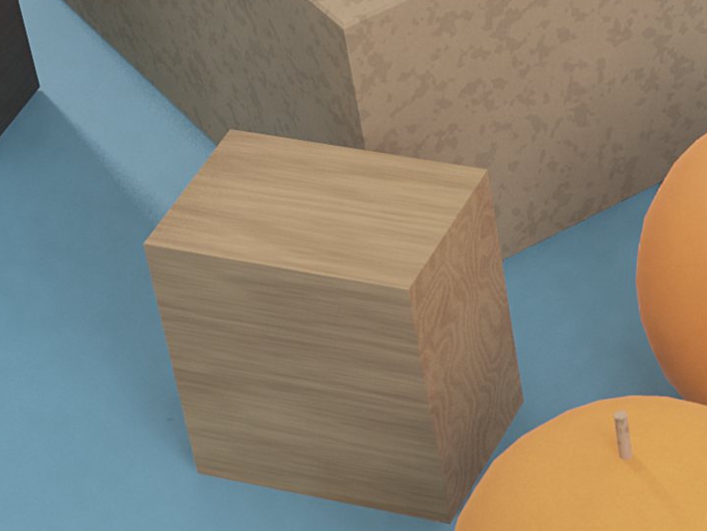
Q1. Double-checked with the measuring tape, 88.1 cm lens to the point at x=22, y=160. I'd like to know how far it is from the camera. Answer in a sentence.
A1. It's 88.1 cm away.

